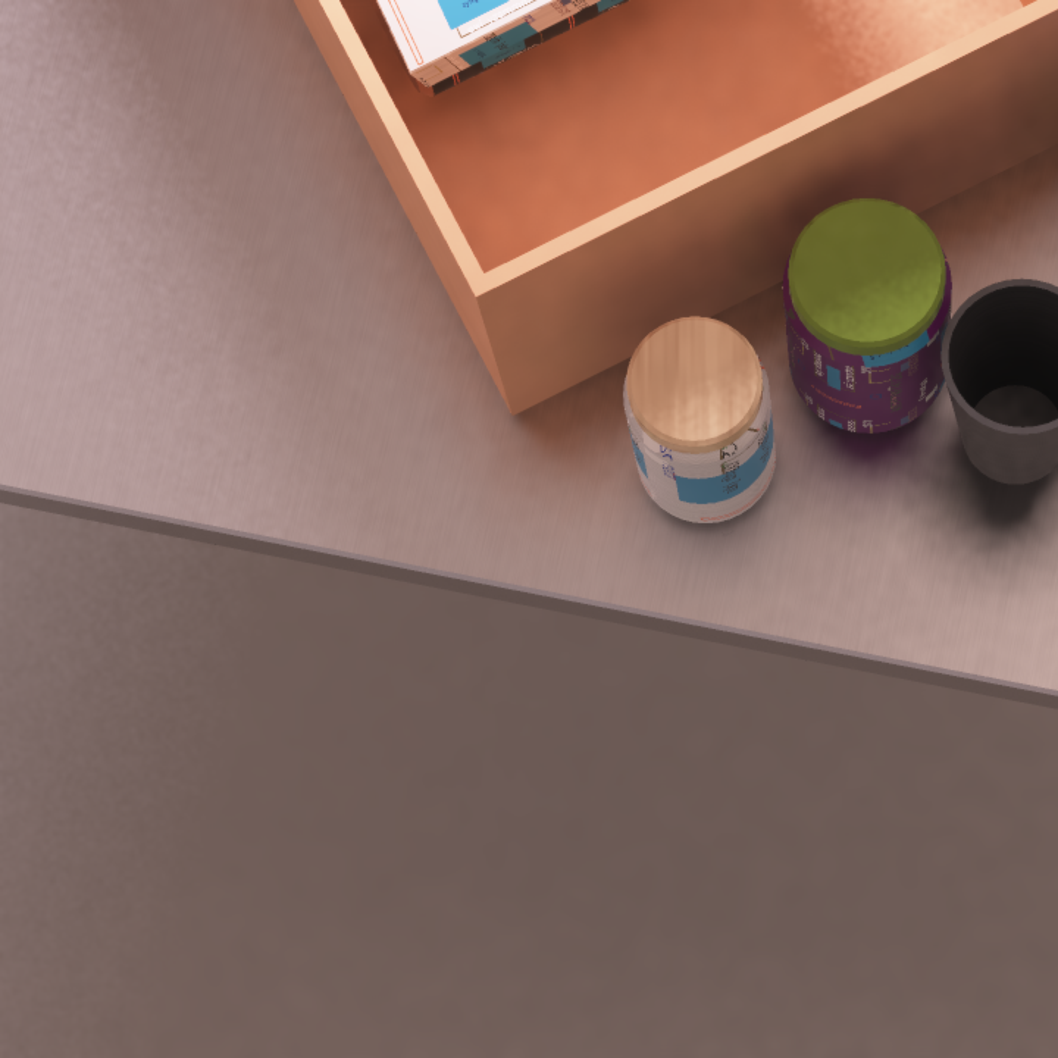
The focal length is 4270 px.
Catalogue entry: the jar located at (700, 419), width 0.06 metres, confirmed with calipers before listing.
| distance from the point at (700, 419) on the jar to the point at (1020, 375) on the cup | 0.18 metres |
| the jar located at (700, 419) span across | 0.06 metres |
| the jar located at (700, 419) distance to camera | 1.77 metres |
